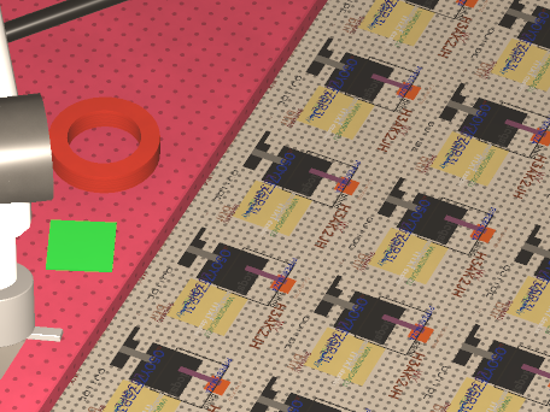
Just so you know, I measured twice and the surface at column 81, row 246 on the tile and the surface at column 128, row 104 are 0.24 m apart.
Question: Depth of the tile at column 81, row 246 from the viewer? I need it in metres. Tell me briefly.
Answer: The camera is 7.06 m from the tile at column 81, row 246.

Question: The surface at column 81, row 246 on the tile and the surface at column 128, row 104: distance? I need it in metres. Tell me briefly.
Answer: That's given as 0.24 m.

